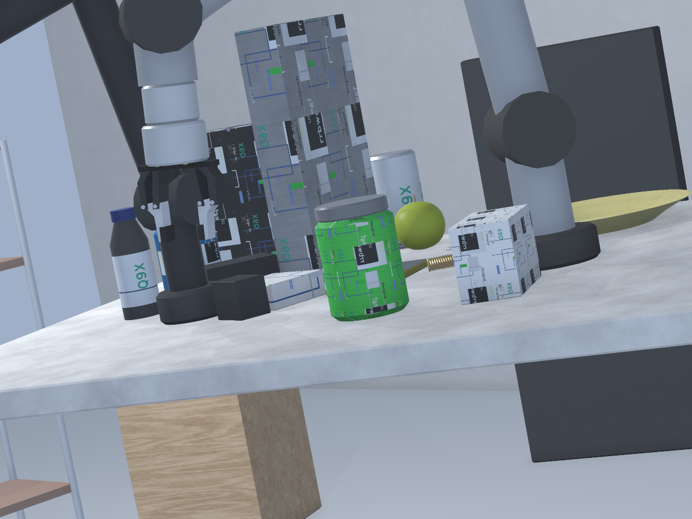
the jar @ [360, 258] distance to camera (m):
1.95
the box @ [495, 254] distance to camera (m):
1.92
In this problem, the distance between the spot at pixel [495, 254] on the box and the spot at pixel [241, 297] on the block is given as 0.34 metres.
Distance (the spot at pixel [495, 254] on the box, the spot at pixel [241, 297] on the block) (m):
0.34
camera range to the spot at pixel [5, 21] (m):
2.11
